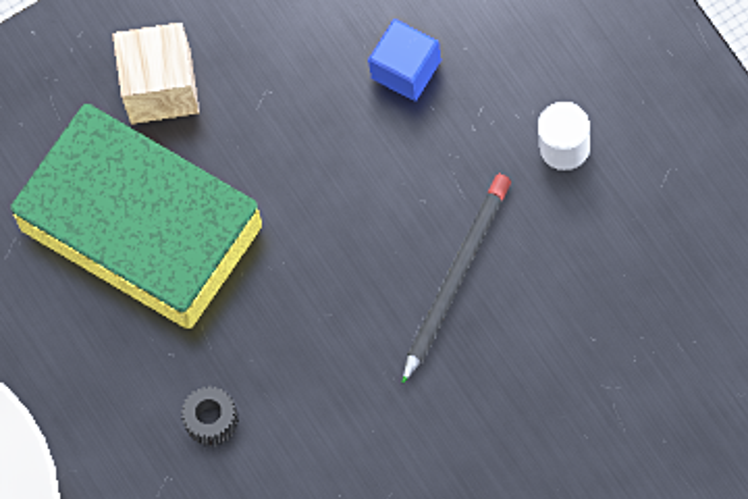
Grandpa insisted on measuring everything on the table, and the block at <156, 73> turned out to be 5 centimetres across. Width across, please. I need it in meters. 0.05
